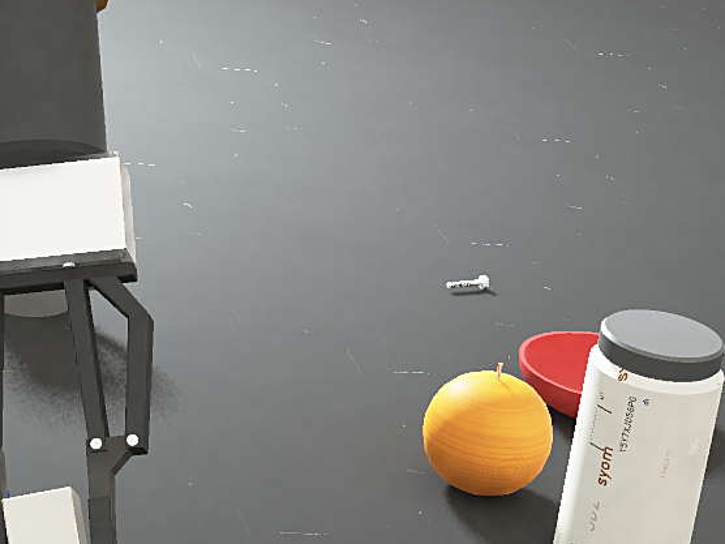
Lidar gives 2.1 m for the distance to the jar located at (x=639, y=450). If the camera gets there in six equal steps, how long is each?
0.35 m
